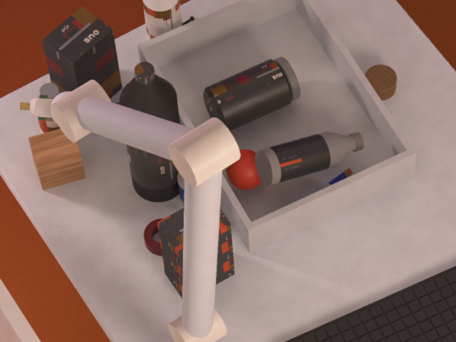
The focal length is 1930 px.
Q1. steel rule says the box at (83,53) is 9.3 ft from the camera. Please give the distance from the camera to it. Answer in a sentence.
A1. The camera sees the box at (83,53) at a depth of 9.3 ft.

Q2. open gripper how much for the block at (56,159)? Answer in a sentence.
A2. The block at (56,159) has a width of 0.2 ft.

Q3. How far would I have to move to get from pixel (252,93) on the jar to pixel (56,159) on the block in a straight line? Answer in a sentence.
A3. Measured point to point, pixel (252,93) on the jar and pixel (56,159) on the block are 1 ft apart.

